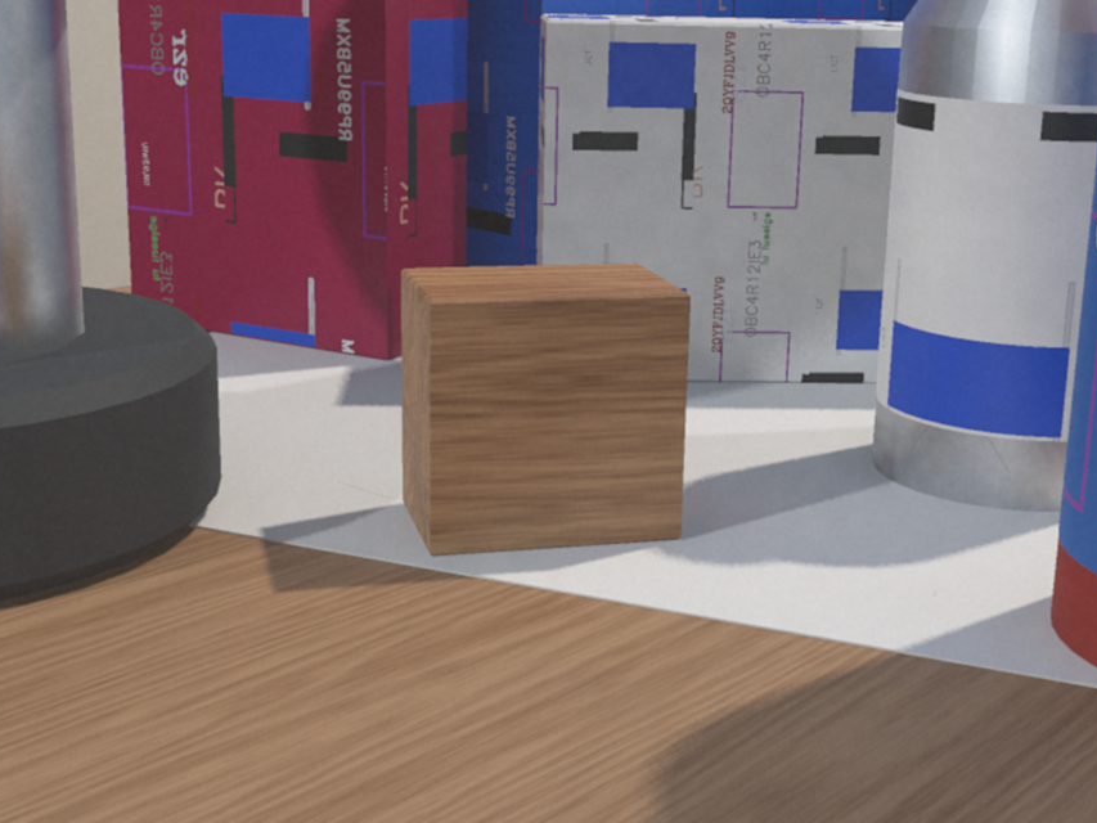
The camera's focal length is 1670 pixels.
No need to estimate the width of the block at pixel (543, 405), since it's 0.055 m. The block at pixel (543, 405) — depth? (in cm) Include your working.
True size = 5.5 cm (your figure)
Opposite edges: (403, 411), (686, 408)
Size in pixels = sqrt((686 - 403)**2 + (411 - 408)**2) = 283 px
Distance from the camera = focal length * true size / size in pixels = 1670 * 5.5 / 283 = 32.5 cm
